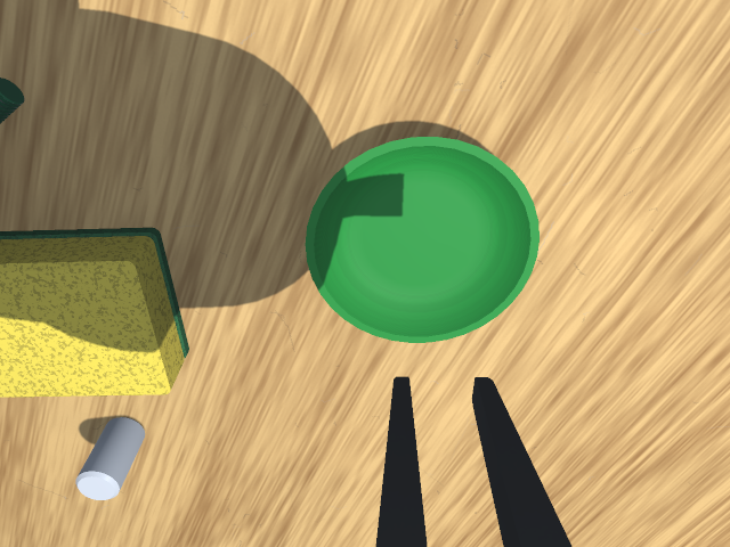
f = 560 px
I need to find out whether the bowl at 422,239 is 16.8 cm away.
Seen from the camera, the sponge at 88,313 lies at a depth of 19.5 cm.
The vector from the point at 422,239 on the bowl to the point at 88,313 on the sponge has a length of 12.1 cm.
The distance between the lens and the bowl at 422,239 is 20.5 cm.
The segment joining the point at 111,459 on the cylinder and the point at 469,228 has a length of 17.9 cm.
